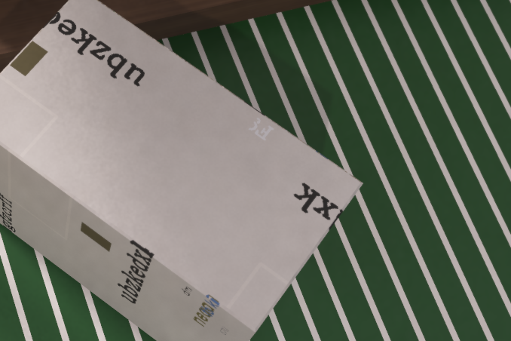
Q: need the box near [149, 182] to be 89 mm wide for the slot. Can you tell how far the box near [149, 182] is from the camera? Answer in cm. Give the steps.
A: Real size ≈ 11.9 cm
Edges: (3, 69), (289, 284)
Apparent size = √((289 - 3)² + (284 - 69)²) = 358 px
Focal length ≈ 1030 px
Distance = focal length · real size / apparent size = 1030 · 11.9 / 358 = 34.2 cm
